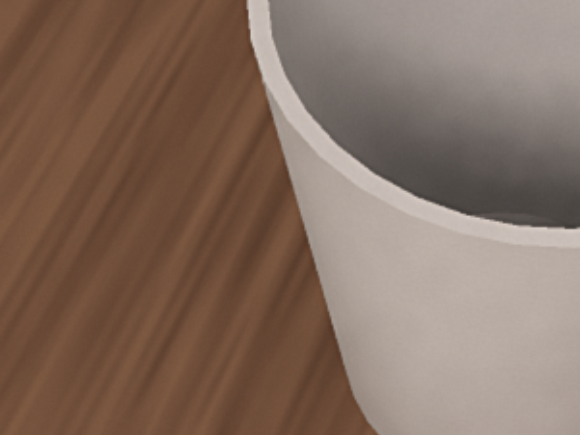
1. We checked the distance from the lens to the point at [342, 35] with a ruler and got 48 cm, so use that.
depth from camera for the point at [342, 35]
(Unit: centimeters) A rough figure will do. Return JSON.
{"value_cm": 48}
